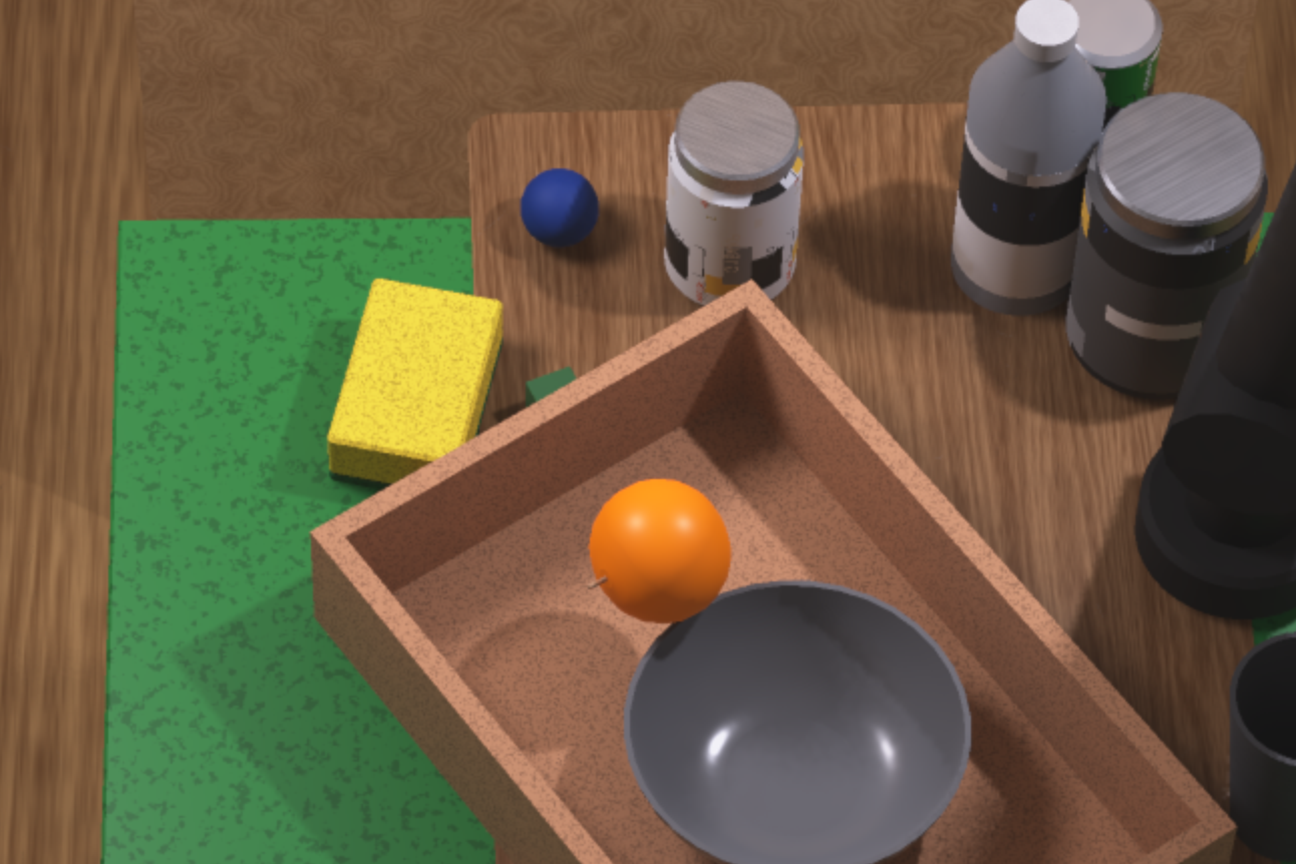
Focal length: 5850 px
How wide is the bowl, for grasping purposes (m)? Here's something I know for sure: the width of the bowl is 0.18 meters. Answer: 0.18 meters
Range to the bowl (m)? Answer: 3.29 meters
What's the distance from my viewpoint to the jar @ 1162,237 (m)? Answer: 3.29 meters
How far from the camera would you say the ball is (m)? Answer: 3.44 meters
